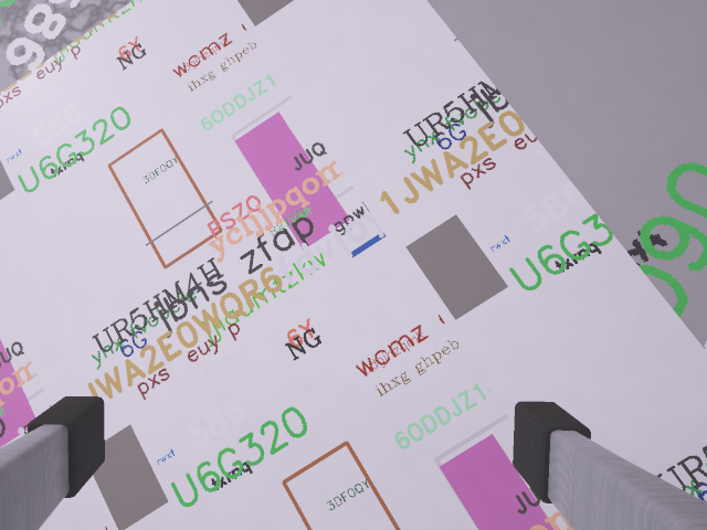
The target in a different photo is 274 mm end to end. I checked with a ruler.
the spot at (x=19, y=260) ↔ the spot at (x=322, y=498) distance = 133 mm
